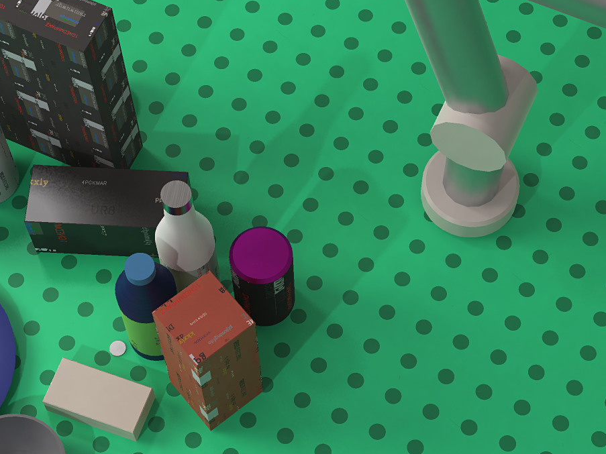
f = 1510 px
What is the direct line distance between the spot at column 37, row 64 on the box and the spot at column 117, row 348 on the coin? It's about 0.32 meters.
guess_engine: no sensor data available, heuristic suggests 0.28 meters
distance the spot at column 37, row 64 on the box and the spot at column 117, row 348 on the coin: The distance is about 0.32 meters.
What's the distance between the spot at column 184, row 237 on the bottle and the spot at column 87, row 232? I'd say 0.17 meters.
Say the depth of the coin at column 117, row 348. Looks like 1.64 meters.
